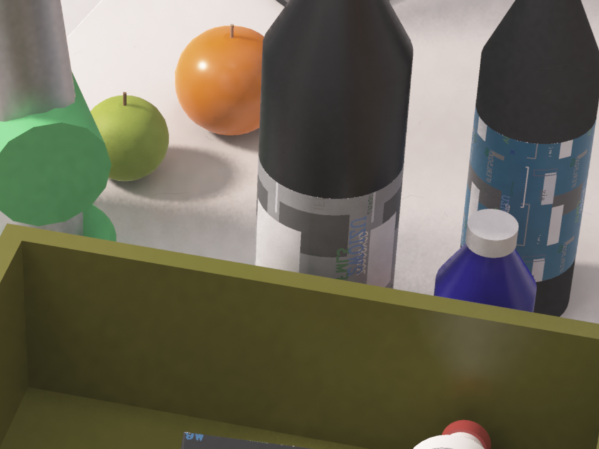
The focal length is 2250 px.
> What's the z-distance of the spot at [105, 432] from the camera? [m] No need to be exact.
1.4 m
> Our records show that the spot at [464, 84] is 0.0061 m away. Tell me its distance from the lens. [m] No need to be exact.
I think there's been a mix-up: it looks like 1.7 m, not 0.0061 m.
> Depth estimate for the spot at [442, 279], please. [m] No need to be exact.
1.3 m
